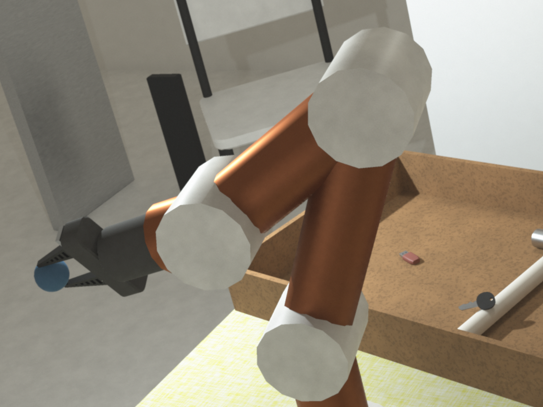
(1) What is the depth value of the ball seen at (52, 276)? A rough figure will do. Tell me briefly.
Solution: Approximately 1.3 m.
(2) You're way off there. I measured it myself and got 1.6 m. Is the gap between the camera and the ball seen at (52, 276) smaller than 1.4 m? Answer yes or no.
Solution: No.
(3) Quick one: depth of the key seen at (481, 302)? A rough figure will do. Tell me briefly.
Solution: Depth: 1.8 m.
